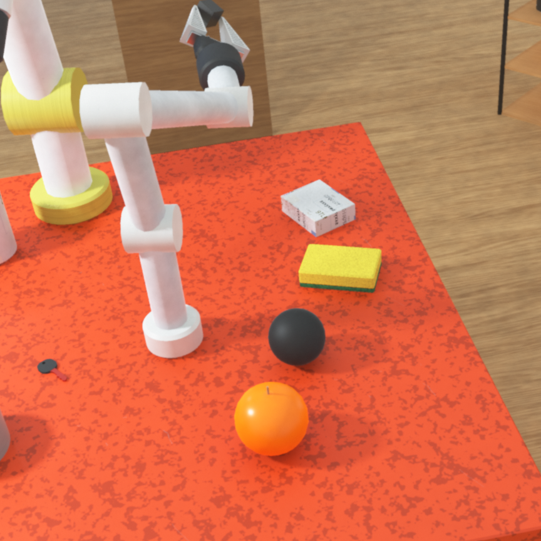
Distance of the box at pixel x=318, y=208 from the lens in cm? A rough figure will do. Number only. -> 130
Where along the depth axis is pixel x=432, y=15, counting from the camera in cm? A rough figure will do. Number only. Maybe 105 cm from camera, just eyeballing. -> 342
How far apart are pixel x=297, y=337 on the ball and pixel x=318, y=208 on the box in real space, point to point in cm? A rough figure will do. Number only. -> 31
